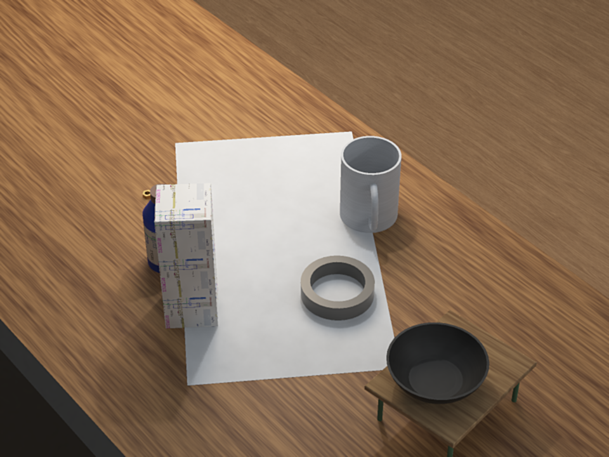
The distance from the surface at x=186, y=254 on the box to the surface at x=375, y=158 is 0.37 metres.
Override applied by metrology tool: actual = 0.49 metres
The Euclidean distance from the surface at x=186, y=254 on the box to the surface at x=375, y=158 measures 0.49 metres.
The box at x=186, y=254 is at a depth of 2.2 metres.
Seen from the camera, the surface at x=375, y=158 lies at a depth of 2.51 metres.
